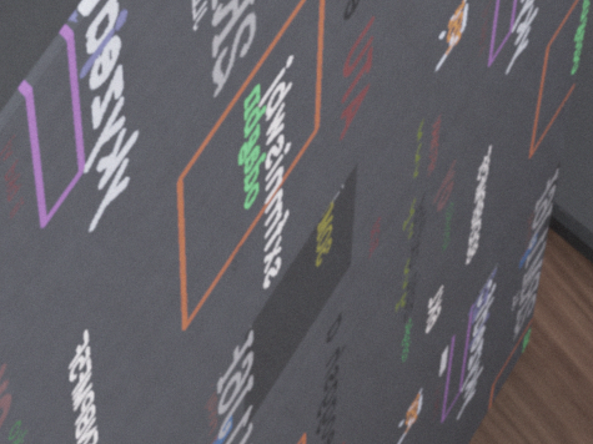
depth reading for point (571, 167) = 605mm
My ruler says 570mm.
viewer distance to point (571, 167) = 570mm
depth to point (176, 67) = 282mm
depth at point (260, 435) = 384mm
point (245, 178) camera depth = 322mm
